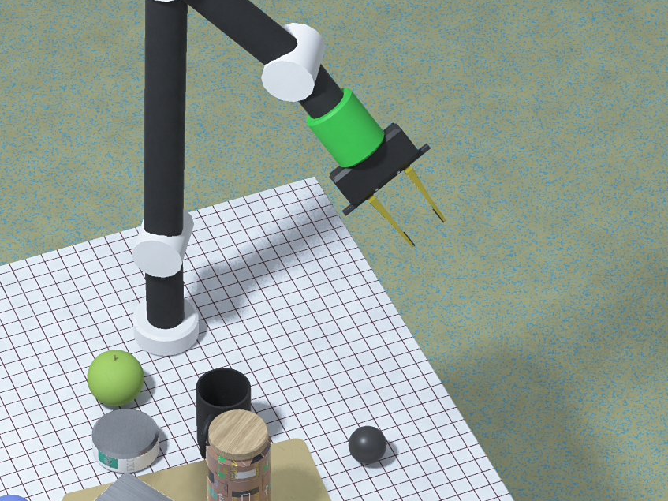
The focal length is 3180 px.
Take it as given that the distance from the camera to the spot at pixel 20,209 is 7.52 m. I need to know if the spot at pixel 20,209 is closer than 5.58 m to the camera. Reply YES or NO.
NO
